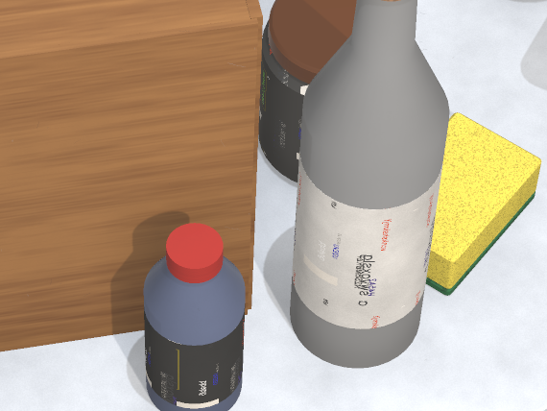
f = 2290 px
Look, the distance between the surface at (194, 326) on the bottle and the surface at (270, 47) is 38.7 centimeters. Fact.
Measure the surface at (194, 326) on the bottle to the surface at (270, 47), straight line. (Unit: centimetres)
38.7

